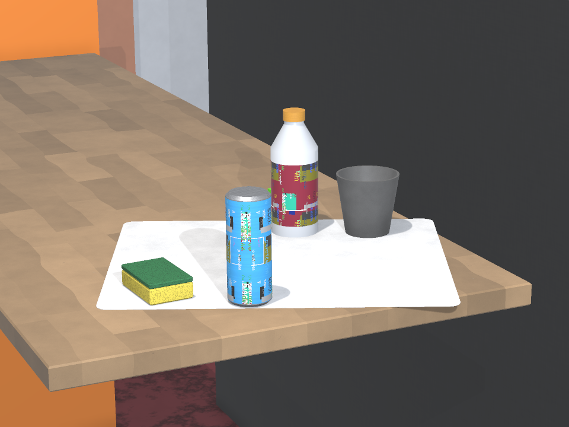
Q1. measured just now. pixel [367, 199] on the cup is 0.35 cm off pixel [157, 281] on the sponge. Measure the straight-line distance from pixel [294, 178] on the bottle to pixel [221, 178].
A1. approx. 0.33m

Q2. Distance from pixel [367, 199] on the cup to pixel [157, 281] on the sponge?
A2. 0.35 cm can't be right. It looks like about 0.35m.

